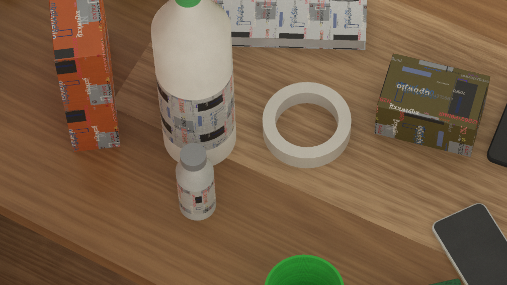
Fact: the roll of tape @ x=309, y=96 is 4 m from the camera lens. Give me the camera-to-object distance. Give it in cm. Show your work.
Distance from the camera ≈ 400.0 cm (given)
So the depth is 400.0 cm.
